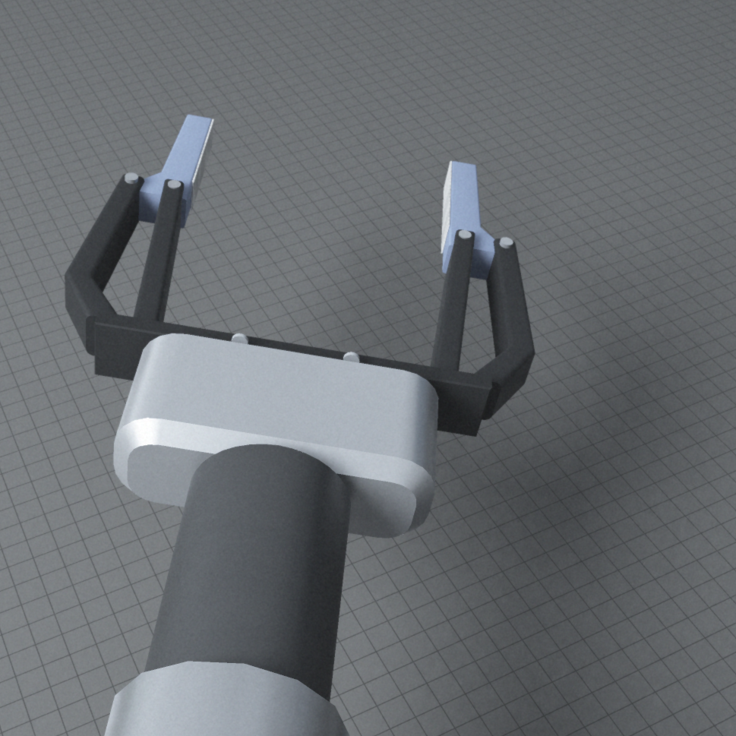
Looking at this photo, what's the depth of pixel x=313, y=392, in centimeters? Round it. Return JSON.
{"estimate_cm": 34}
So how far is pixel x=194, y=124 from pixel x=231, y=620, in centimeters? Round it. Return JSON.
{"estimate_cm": 23}
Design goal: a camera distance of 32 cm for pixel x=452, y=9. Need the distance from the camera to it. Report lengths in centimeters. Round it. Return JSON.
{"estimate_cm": 77}
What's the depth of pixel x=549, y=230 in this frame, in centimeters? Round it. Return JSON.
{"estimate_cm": 59}
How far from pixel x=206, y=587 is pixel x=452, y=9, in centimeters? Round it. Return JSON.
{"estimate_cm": 57}
